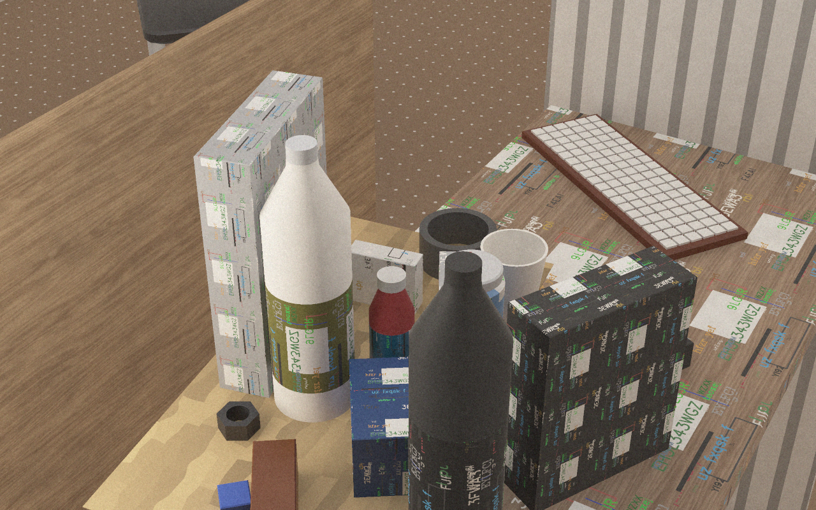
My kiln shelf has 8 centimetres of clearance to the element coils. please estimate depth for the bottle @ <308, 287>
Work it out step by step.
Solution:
Actual size ≈ 8.6 cm
Opposite edges: (264, 280), (352, 277)
Apparent size = √((352 - 264)² + (280 - 277)²) = 88 px
Focal length ≈ 1200 px
Distance from the camera = focal length · actual size / apparent size = 1200 · 8.6 / 88 = 117.3 cm
